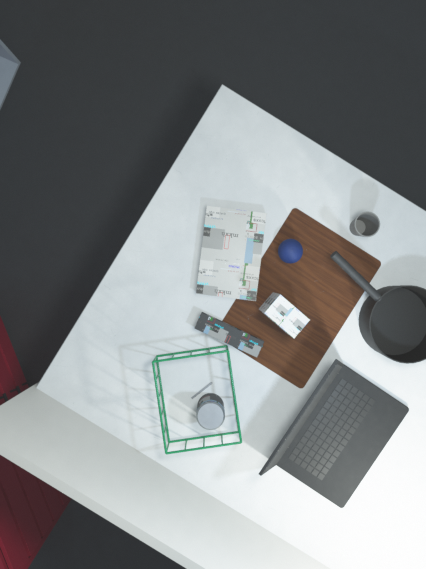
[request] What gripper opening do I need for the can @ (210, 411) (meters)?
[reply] 0.07 m
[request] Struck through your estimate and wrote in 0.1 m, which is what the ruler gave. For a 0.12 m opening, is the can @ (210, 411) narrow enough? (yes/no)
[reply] yes
